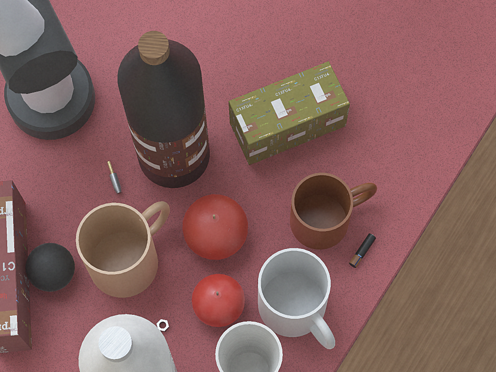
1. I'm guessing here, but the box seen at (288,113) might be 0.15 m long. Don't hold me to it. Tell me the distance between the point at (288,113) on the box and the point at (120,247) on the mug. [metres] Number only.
0.26
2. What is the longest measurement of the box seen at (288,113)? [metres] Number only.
0.14
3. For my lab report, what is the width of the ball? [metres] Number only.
0.06
